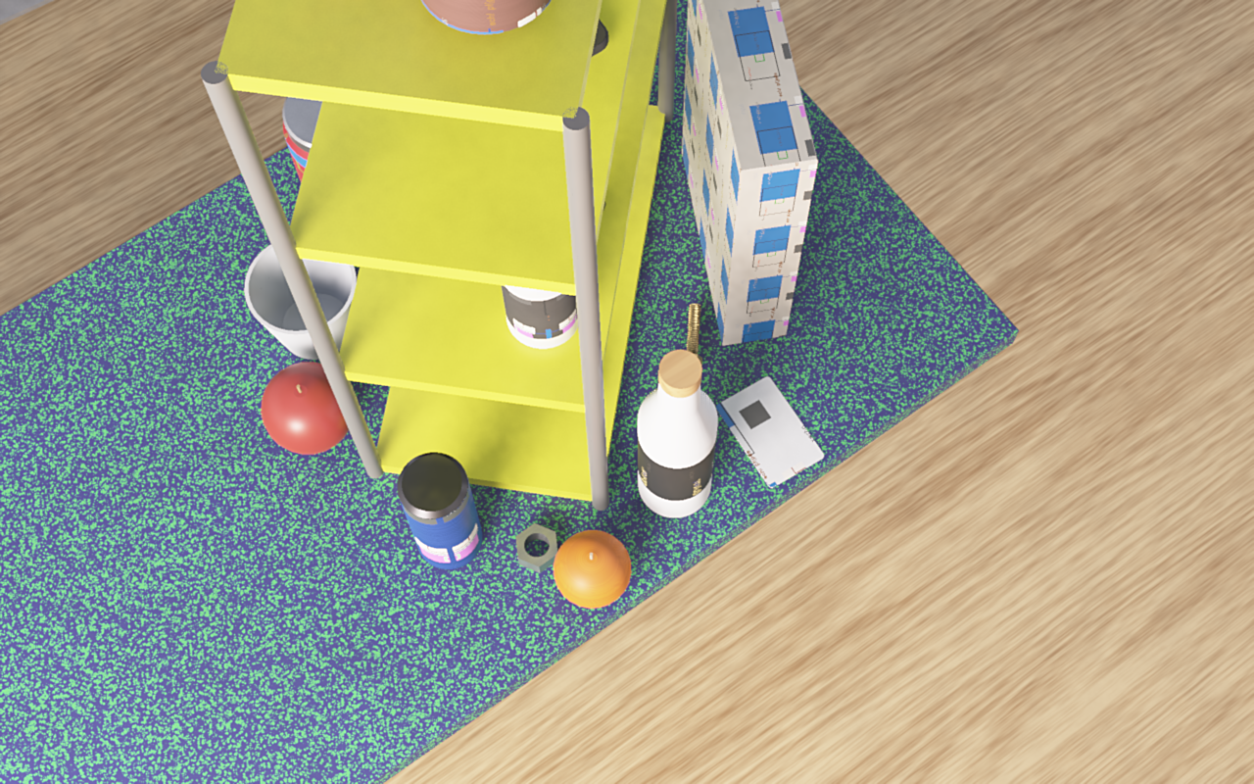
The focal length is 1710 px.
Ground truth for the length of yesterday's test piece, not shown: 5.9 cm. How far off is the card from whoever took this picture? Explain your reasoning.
Actual span ~ 8.5 cm
Endpoints: (741, 390), (798, 473)
Apparent span = sqrt((798 - 741)**2 + (473 - 390)**2) = 101 px
Distance from the camera = focal length * actual span / apparent span = 1710 * 8.5 / 101 = 143.9 cm
